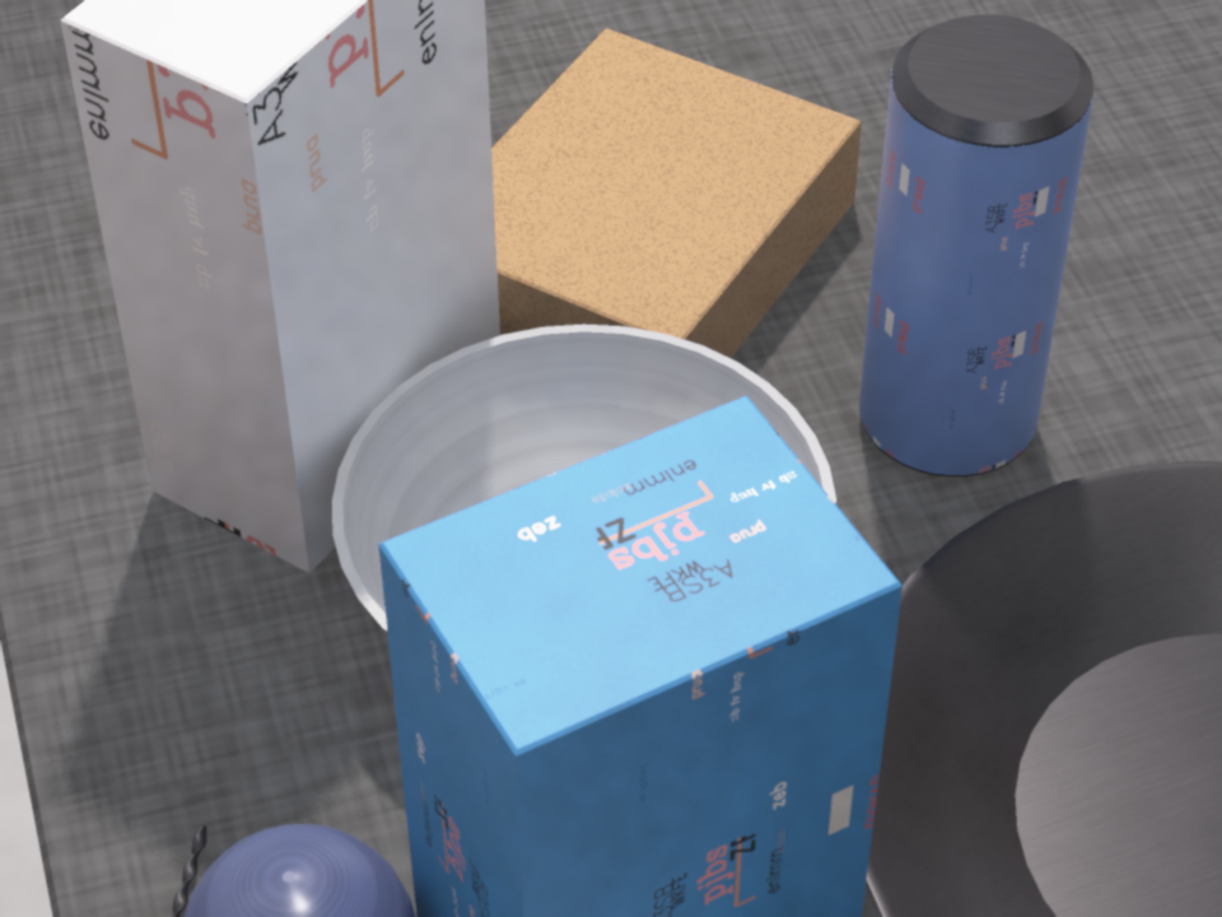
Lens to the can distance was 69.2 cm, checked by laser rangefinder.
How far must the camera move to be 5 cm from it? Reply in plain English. That would be 64.2 cm.
